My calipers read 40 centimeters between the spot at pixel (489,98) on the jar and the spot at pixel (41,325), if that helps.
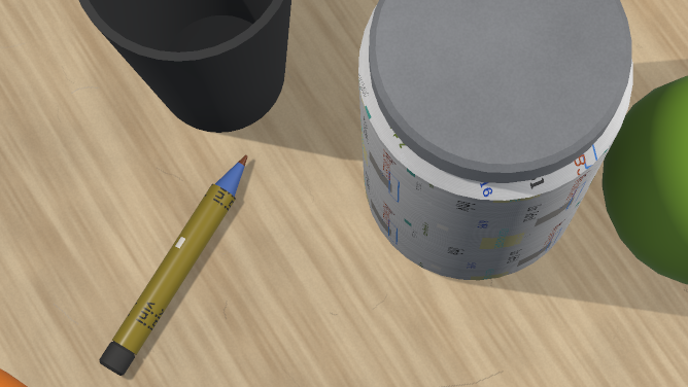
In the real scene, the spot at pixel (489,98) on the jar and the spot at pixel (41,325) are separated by 40 centimeters, point to point.
